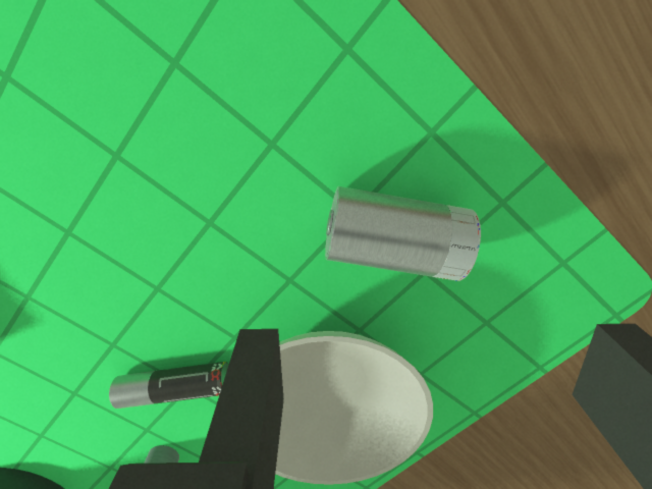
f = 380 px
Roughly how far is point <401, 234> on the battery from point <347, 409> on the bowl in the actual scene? 0.134 metres
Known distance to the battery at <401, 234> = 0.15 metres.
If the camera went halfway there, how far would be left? 0.075 metres
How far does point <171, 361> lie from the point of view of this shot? 0.217 metres
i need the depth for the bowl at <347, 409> 0.229 metres
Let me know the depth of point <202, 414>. 0.236 metres
